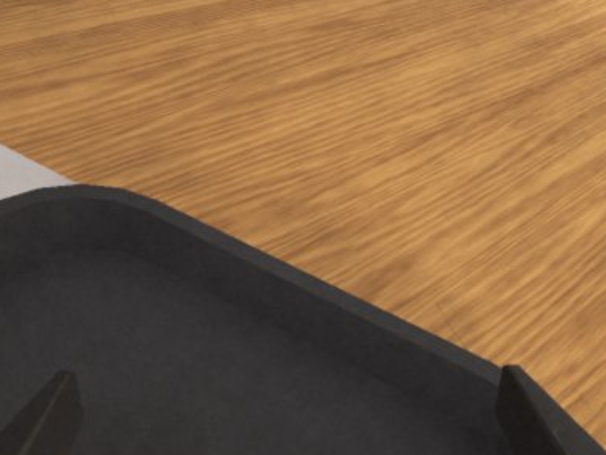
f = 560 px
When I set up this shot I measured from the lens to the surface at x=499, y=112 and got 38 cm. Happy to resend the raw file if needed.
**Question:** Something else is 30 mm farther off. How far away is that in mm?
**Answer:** 410 mm.

